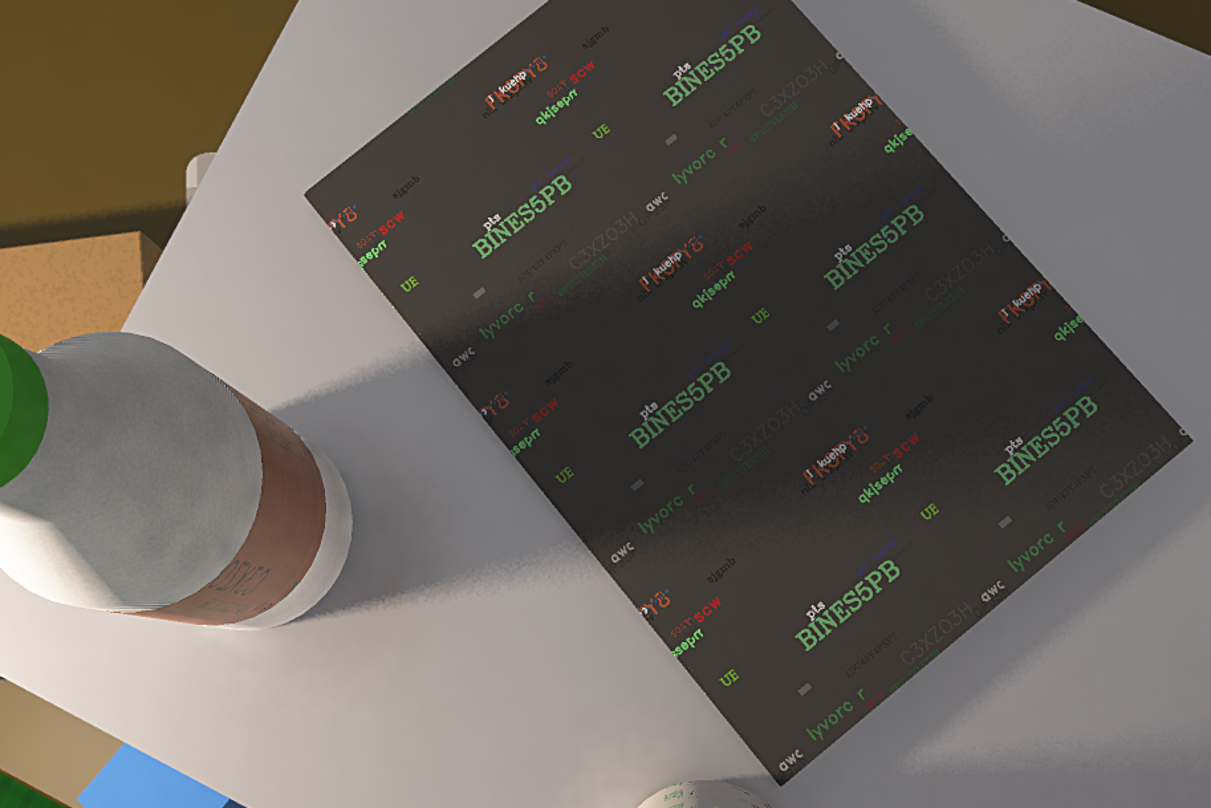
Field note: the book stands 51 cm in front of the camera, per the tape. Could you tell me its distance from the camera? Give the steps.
Depth ≈ 51.0 cm (as stated)
No estimate is needed, so the answer is 51.0 cm.
